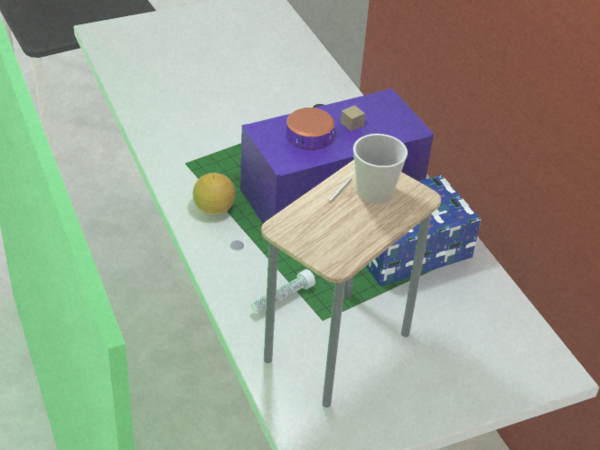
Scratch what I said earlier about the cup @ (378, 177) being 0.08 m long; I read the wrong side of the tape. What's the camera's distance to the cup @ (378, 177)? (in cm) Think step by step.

Physical size ≈ 10.0 cm
Endpoints: (380, 134), (380, 202)
Size in the image = 202 - 134 = 68 px
Focal length ≈ 1020 px
Distance = focal length × physical size / size in the image = 1020 × 10.0 / 68 = 150.0 cm
